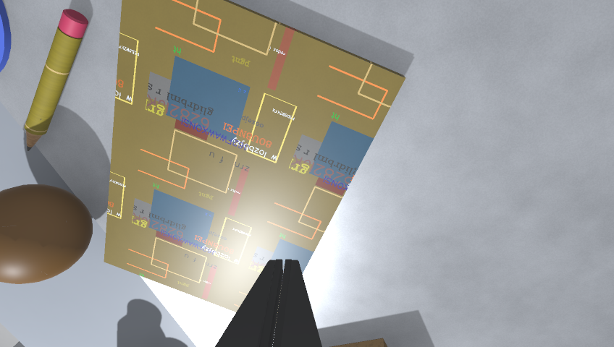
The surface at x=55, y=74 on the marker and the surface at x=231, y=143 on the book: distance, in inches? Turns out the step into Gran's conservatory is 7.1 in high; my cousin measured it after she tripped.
4.3
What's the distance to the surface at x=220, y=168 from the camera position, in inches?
7.8
